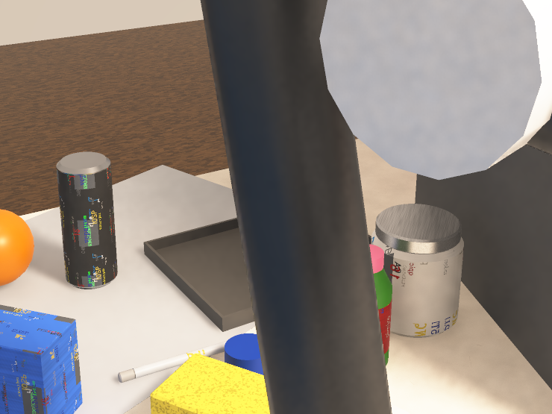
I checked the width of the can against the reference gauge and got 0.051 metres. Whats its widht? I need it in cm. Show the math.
Physical size: about 5.1 cm (from the question)
No estimate is needed, so the answer is 5.1 cm.
